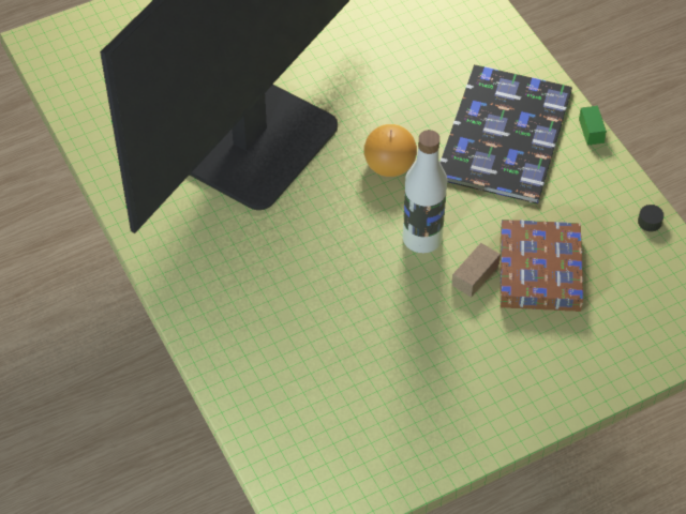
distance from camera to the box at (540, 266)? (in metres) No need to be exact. 2.4 m
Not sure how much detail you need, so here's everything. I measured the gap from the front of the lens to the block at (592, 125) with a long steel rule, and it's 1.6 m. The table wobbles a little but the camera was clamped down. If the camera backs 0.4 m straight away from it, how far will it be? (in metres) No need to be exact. 2 m
